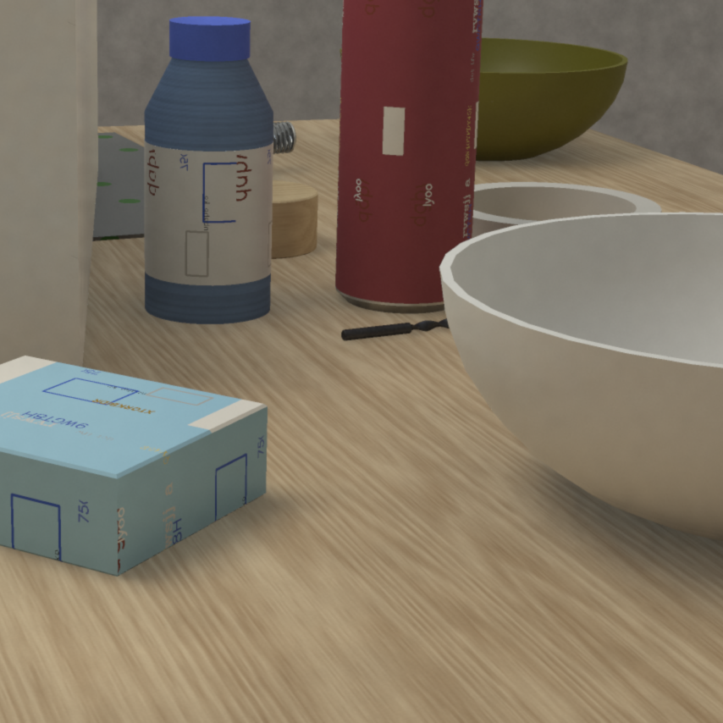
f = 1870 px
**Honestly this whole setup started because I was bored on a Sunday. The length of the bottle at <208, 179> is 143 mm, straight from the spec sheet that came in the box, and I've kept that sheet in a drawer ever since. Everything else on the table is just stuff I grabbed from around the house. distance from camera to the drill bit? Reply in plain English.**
869 mm.

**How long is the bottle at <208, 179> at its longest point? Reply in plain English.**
From what you told me, 143 mm.

